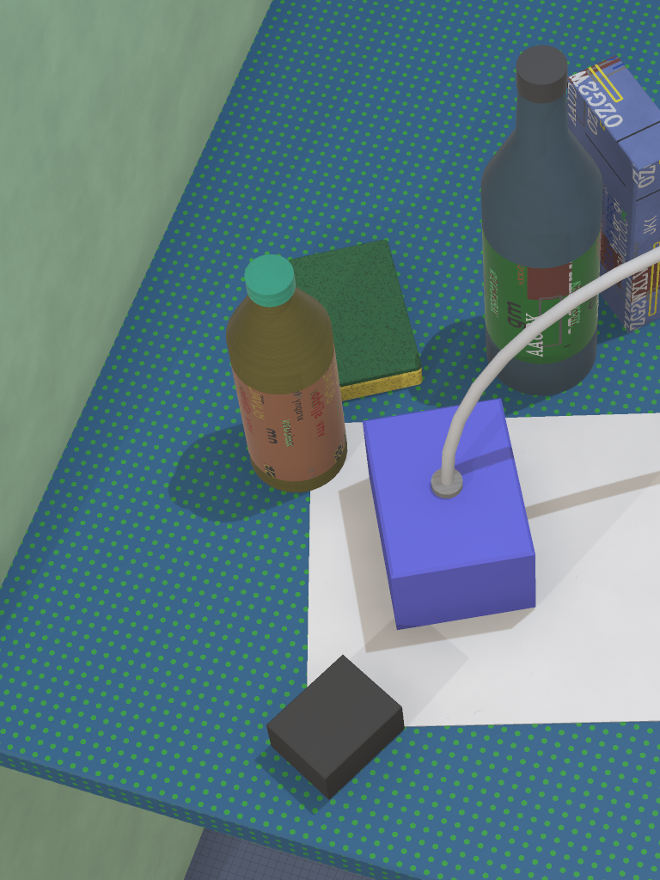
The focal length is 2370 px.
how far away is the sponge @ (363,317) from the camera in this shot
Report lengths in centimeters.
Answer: ~163 centimetres
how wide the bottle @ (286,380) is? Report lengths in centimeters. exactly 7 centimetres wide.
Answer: 7 centimetres
